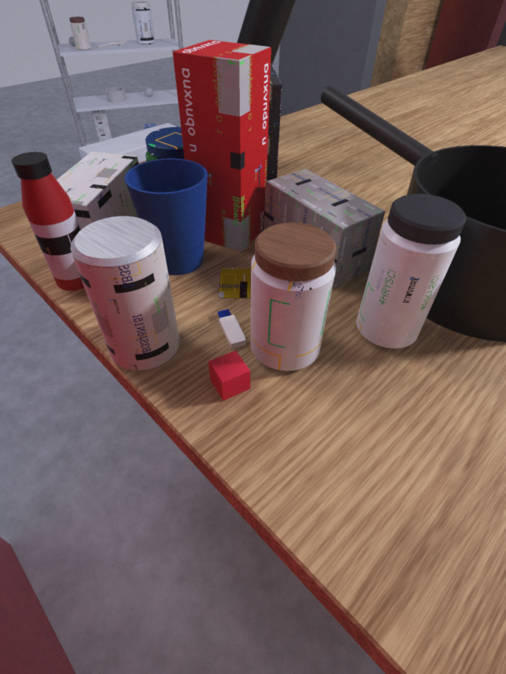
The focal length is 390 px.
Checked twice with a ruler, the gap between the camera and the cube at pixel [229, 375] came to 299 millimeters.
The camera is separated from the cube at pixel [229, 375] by 299 millimeters.
